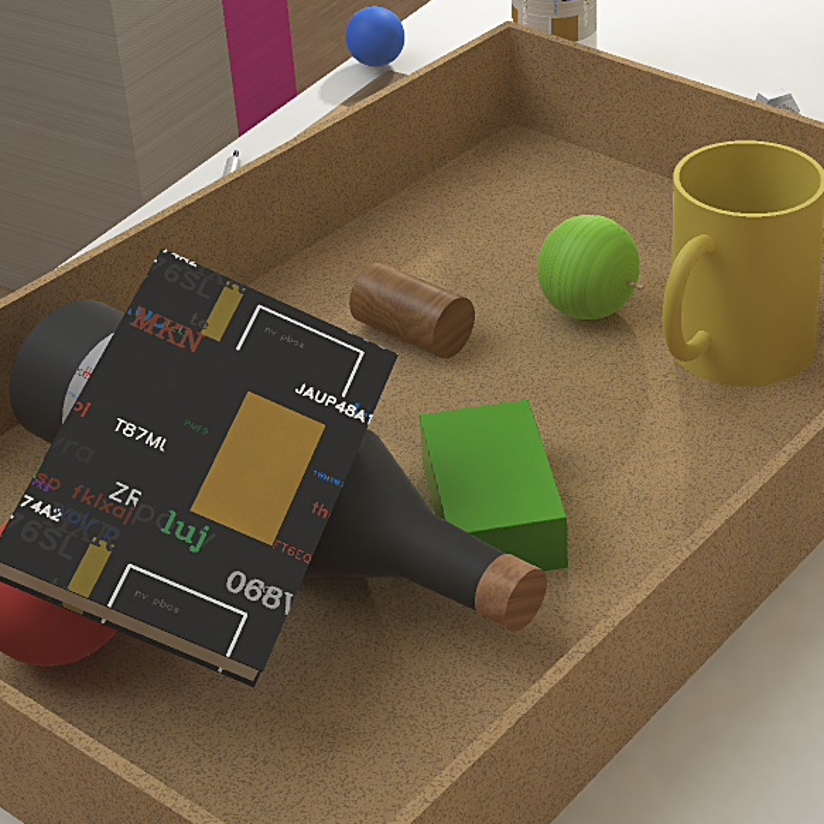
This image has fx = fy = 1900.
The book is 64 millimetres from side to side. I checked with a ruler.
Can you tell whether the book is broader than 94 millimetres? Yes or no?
no
